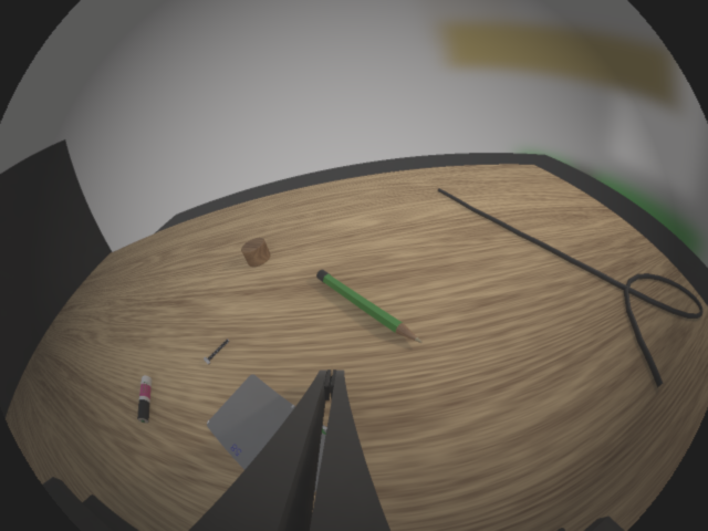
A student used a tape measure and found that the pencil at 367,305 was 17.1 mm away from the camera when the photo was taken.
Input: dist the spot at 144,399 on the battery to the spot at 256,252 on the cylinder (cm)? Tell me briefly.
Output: The distance is about 19.1cm.
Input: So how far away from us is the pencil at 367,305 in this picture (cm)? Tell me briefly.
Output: Roughly 17.1cm. The 17.1 mm figure must have the wrong number or unit.
